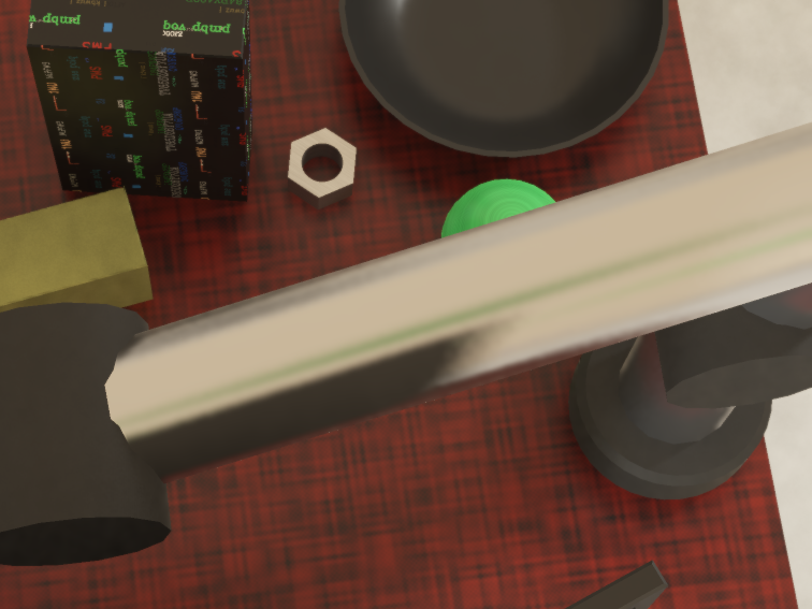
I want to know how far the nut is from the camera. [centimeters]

Estimated at 107.6 centimetres.

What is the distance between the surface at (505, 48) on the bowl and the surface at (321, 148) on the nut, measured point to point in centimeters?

That's roughly 10.9 centimetres.

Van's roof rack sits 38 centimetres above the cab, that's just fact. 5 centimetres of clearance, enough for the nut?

Yes.

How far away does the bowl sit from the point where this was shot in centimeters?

I'd estimate 109.7 centimetres.

